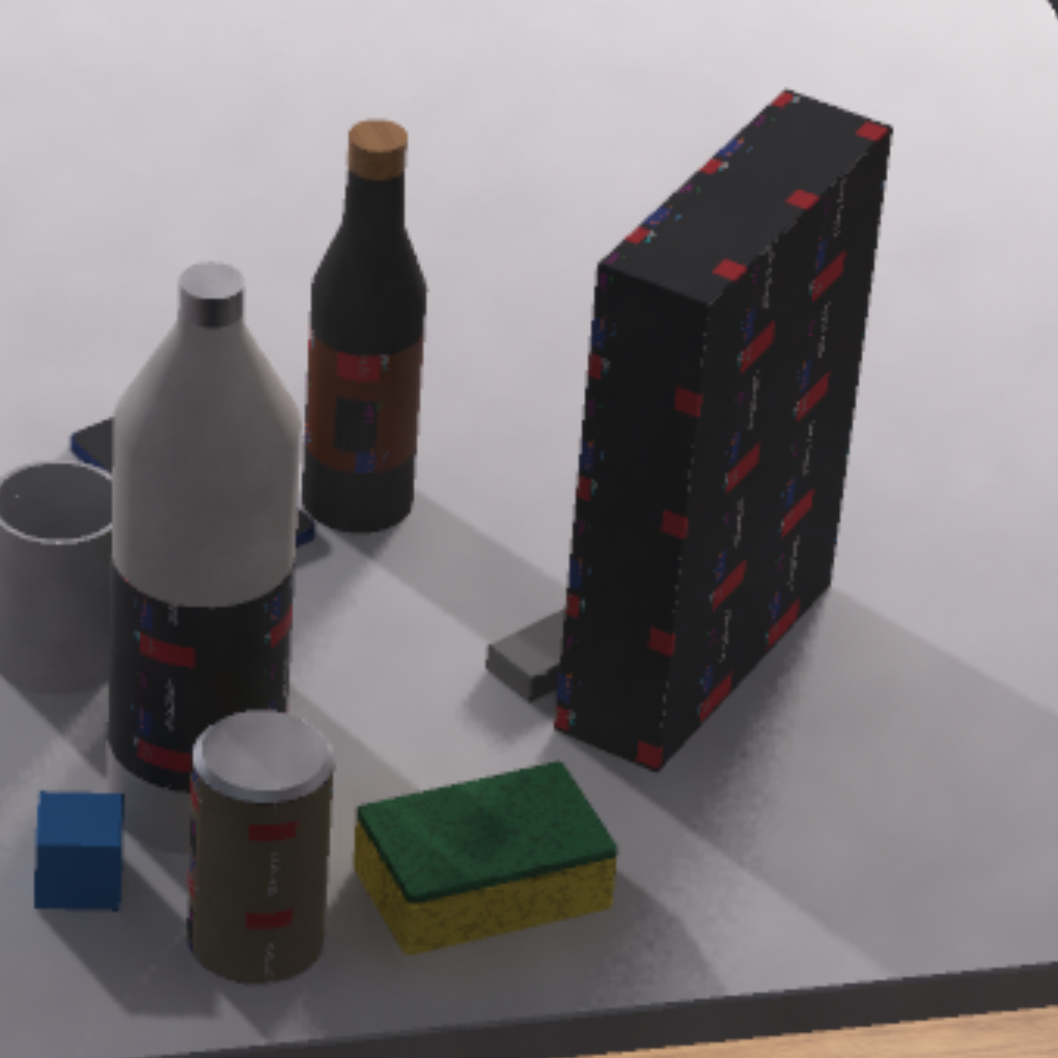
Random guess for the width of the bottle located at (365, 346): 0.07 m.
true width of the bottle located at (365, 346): 0.06 m
